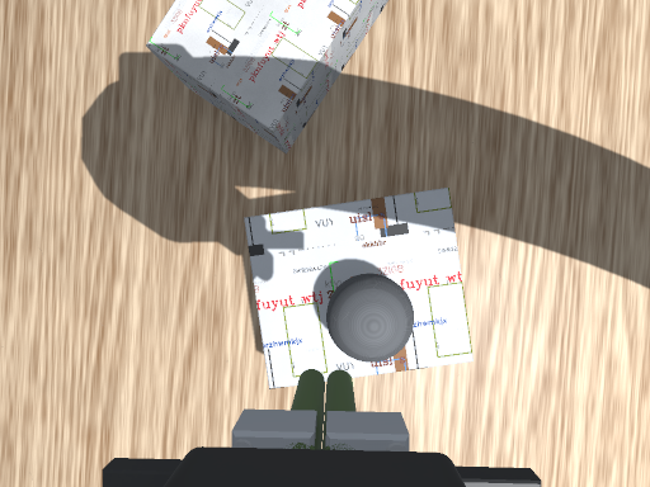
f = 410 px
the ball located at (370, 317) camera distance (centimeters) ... 23.9
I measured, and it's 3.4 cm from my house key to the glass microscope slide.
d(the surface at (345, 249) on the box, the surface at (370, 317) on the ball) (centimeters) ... 6.9
